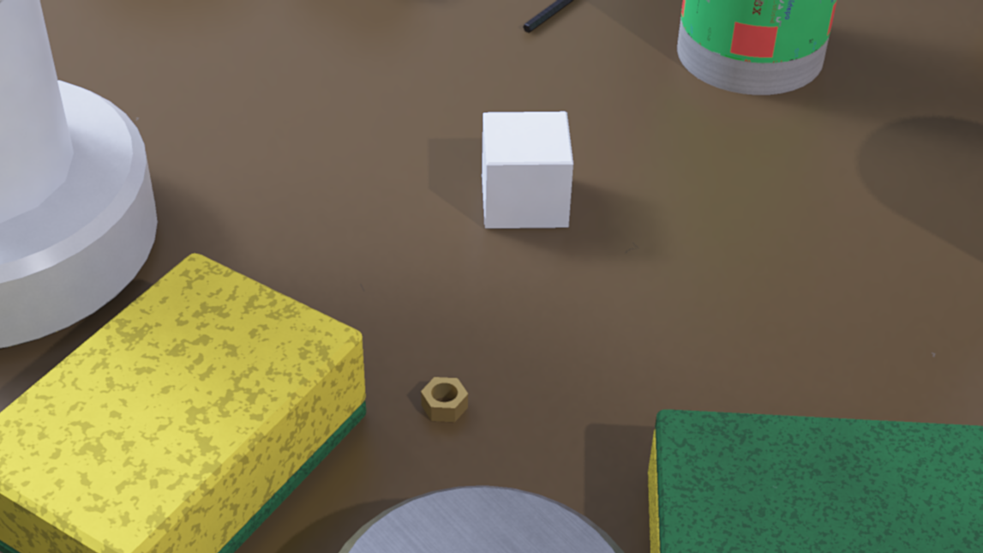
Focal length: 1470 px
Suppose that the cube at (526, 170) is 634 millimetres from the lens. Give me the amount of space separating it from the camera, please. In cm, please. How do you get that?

Depth = 63.4 cm (from the question)
There's nothing to calculate: the depth is 63.4 cm.
